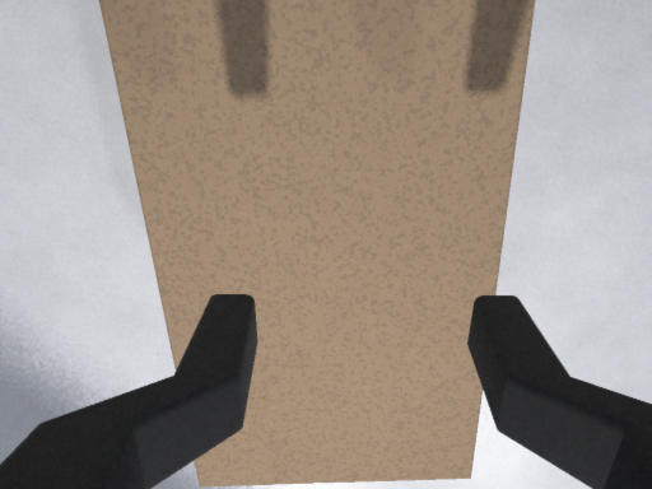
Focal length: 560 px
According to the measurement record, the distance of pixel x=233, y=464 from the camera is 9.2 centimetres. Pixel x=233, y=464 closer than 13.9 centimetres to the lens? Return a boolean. true
